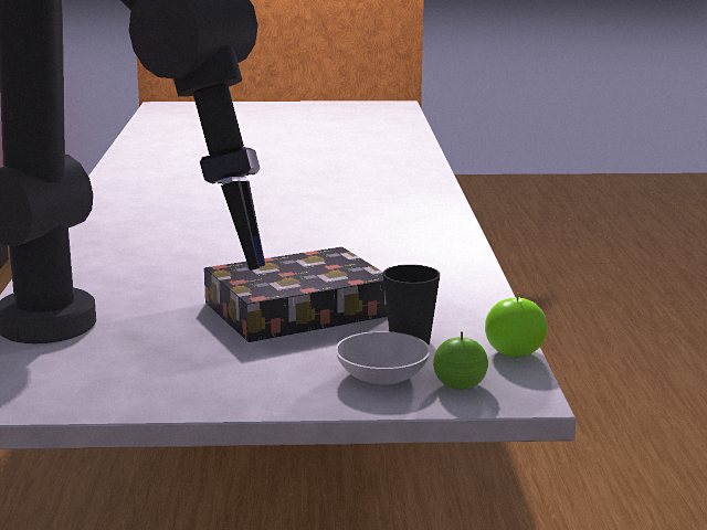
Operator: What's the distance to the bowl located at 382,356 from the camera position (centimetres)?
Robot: 141cm
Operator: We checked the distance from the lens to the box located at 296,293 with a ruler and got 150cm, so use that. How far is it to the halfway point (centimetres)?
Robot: 75cm
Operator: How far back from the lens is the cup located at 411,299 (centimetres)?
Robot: 143cm
